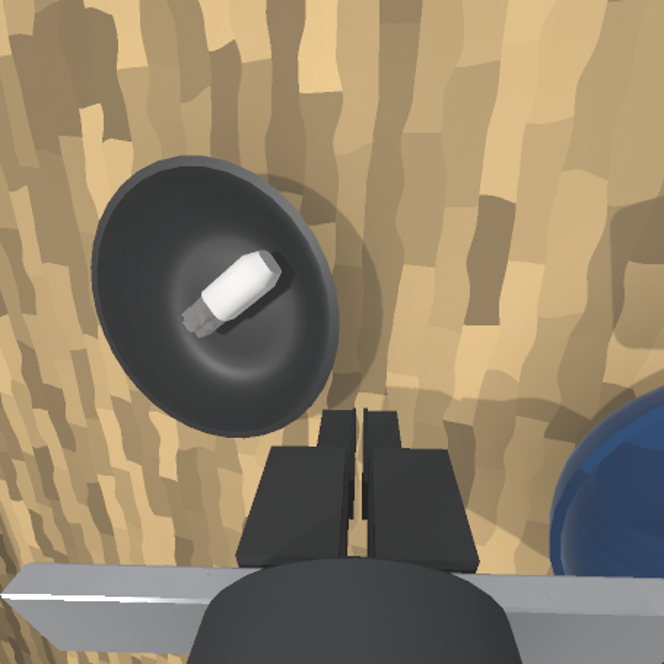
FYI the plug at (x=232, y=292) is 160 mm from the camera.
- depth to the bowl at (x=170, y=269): 188 mm
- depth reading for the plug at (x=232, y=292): 160 mm
